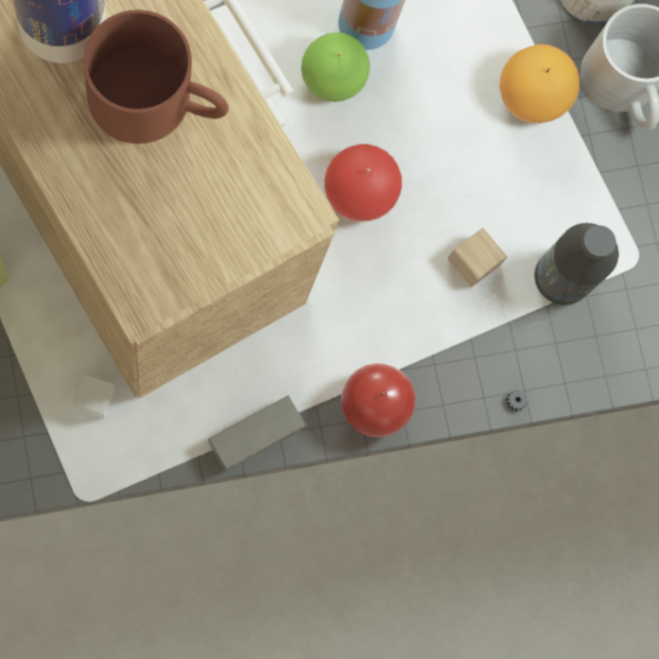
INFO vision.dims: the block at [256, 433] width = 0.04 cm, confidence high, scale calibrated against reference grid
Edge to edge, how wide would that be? It looks closer to 0.04 metres, so I'd double-check that 0.04 cm.
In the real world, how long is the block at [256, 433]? around 0.09 metres
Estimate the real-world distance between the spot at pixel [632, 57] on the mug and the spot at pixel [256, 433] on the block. around 0.56 metres
